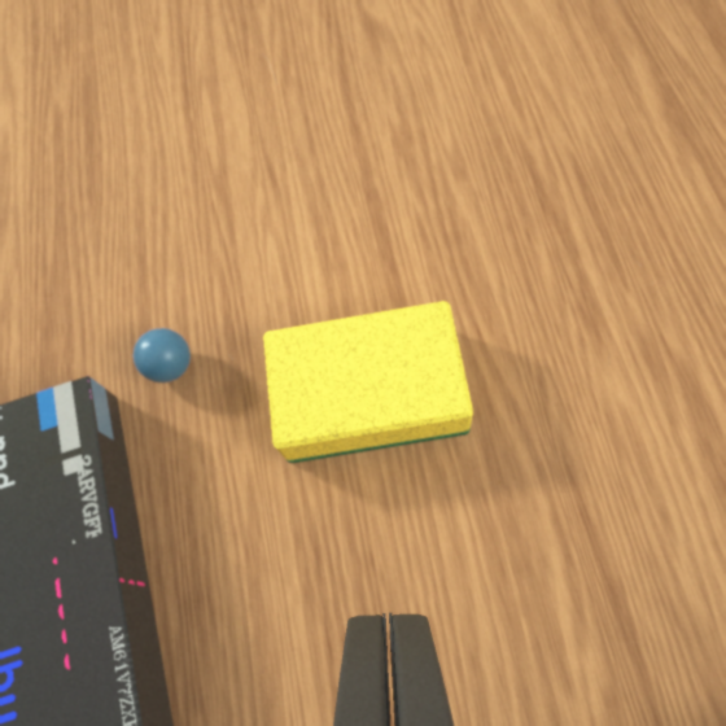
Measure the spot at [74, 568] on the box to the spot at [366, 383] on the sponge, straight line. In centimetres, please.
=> Approximately 14.6cm.
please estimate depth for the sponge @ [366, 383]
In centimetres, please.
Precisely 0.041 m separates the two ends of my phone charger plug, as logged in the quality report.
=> Approximately 29.9cm.
